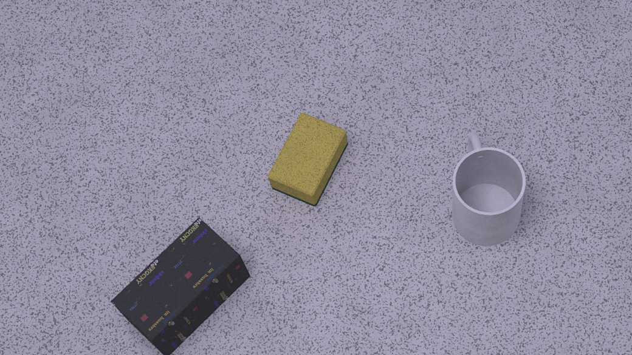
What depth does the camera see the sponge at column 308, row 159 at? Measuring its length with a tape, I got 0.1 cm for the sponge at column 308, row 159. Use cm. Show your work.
0.1 cm can't be right, so I'll go by the picture.
Physical size ~ 9.4 cm
Endpoints: (289, 196), (326, 122)
Apparent size = sqrt((326 - 289)**2 + (196 - 122)**2) = 83 px
Focal length ~ 1230 px
Distance from the camera = focal length * physical size / apparent size = 1230 * 9.4 / 83 = 139.3 cm
